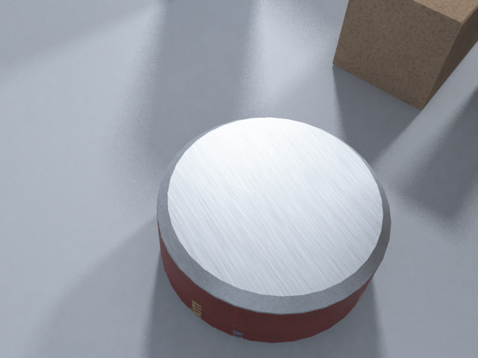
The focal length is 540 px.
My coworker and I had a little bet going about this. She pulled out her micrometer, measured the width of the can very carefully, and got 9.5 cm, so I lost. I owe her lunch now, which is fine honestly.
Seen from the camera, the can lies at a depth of 21.5 cm.
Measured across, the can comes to 9.5 cm.
